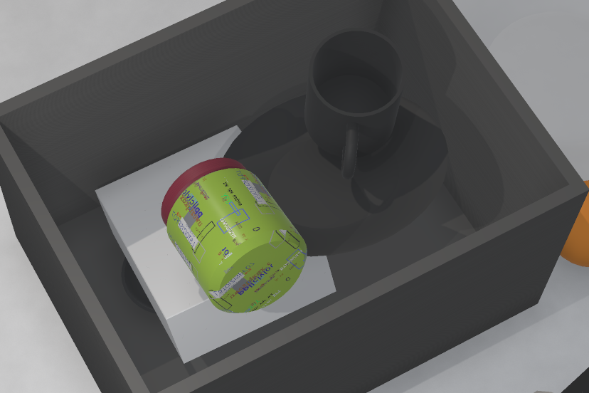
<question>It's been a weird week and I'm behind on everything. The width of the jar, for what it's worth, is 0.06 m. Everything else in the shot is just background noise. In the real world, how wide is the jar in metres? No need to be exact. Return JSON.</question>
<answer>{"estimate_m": 0.06}</answer>
